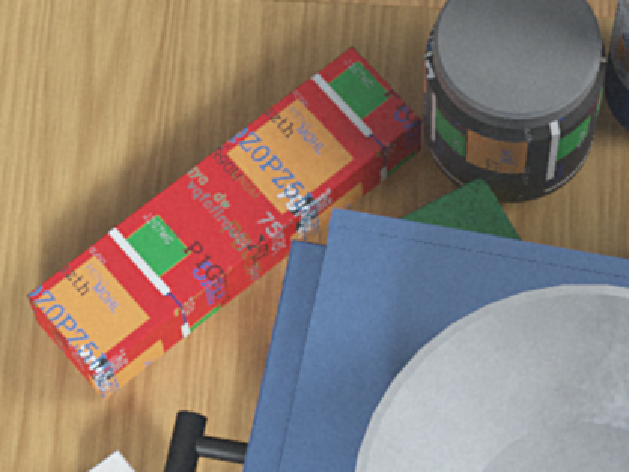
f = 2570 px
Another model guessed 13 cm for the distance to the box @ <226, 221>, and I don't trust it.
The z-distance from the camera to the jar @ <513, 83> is 110.5 cm.
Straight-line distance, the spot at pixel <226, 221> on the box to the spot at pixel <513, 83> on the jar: 14.5 cm.
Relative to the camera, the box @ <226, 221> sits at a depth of 114.2 cm.
